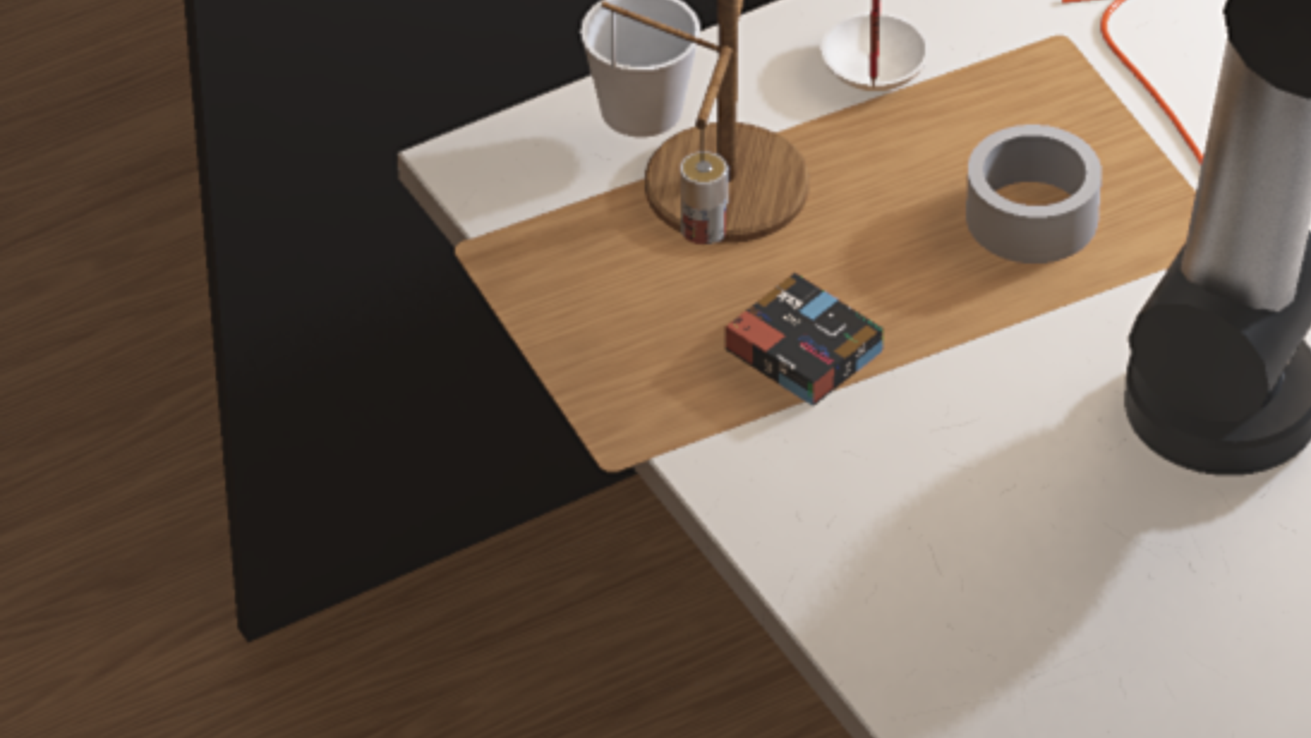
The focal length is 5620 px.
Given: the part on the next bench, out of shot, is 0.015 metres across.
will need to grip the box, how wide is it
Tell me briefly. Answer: 0.09 metres or so.
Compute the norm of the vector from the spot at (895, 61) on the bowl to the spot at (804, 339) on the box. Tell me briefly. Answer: ~0.33 metres
